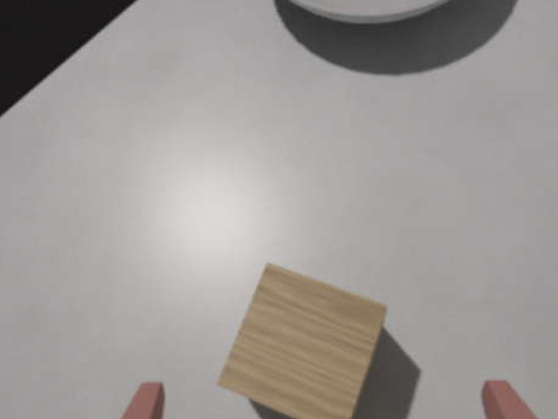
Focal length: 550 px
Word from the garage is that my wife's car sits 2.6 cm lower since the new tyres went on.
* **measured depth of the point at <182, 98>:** 32 cm.
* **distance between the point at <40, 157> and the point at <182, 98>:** 9 cm.
